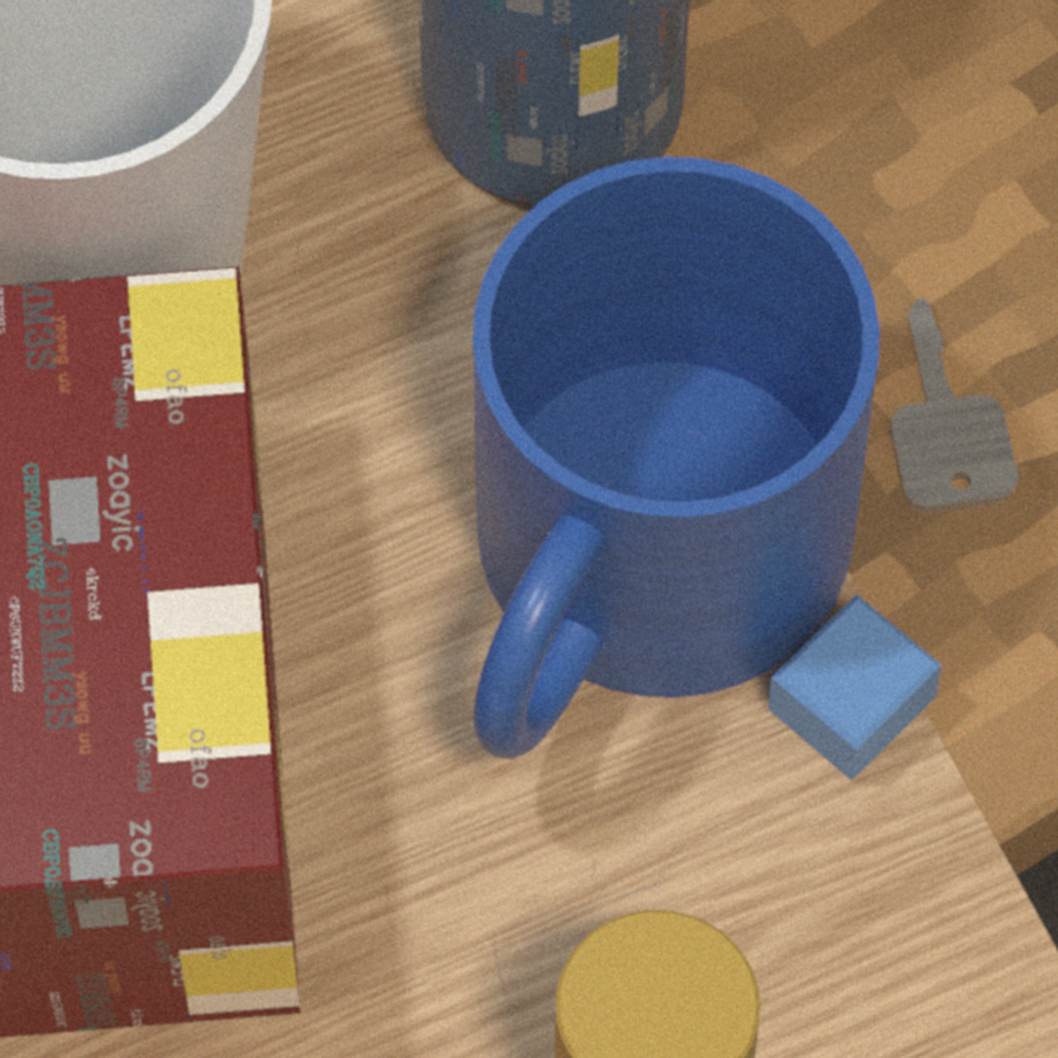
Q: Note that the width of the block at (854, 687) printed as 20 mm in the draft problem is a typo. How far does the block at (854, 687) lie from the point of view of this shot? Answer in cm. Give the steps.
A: Actual span ≈ 2.7 cm
Edges: (802, 738), (904, 636)
Span in pixels = sqrt((904 - 802)^2 + (738 - 636)^2) = 144 px
Focal length ≈ 5090 px
Distance = focal length * actual span / span in pixels = 5090 * 2.7 / 144 = 95.4 cm
